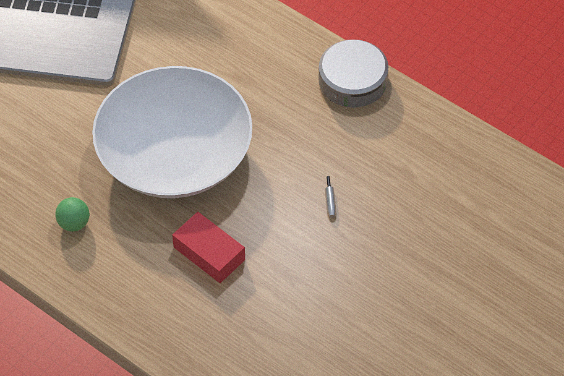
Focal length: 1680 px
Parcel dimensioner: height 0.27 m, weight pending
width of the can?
The width across the can works out to 0.08 m.
